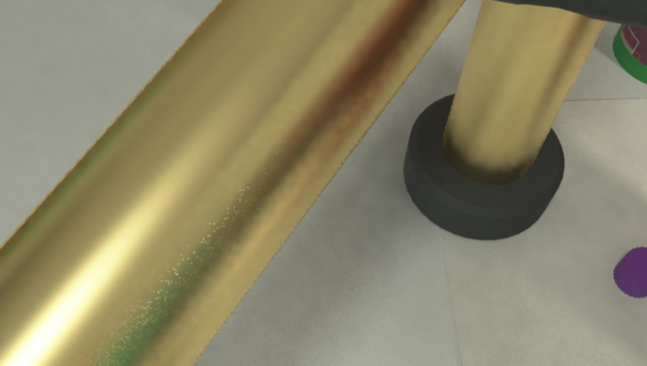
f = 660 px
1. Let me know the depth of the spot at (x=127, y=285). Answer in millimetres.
141 mm
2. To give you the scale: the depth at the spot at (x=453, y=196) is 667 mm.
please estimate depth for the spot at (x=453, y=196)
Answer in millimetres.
667 mm
